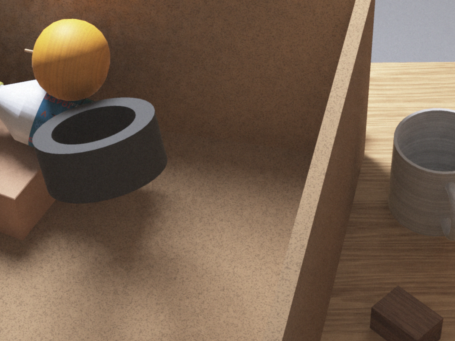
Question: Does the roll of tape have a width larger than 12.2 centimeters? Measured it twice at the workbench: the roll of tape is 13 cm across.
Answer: Yes.

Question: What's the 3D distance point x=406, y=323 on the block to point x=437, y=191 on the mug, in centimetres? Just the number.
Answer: 16.6

